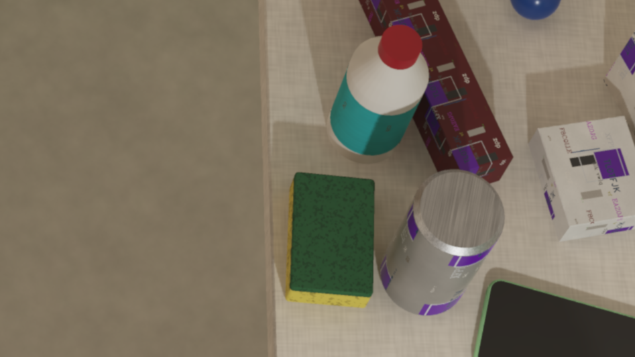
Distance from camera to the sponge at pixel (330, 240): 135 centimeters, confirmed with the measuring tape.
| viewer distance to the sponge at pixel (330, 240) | 135 centimeters |
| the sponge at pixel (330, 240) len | 10 centimeters |
